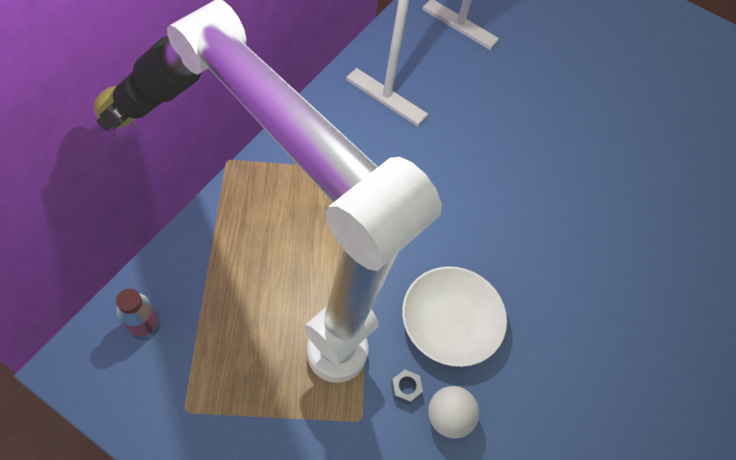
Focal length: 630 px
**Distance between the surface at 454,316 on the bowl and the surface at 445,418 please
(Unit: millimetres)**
172 millimeters.

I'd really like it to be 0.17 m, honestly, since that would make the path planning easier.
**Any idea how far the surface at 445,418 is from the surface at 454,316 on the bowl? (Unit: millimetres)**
172 millimeters.

